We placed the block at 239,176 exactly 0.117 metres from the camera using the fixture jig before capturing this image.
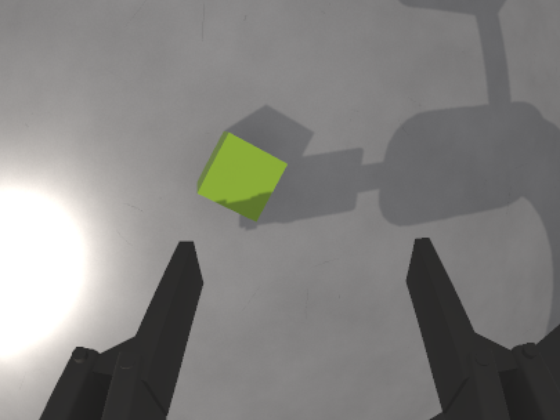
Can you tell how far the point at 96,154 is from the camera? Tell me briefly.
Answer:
The z-distance from the camera to the point at 96,154 is 0.124 metres.
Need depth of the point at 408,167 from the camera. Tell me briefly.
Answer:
Measured from the camera, the point at 408,167 is 0.155 metres away.
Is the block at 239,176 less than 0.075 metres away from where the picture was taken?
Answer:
no
